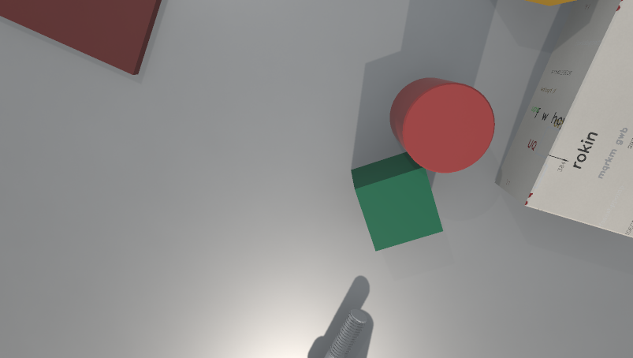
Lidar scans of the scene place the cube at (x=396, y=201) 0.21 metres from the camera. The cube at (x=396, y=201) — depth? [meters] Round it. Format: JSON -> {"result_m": 0.21}
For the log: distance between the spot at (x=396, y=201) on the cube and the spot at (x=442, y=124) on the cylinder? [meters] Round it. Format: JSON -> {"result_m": 0.04}
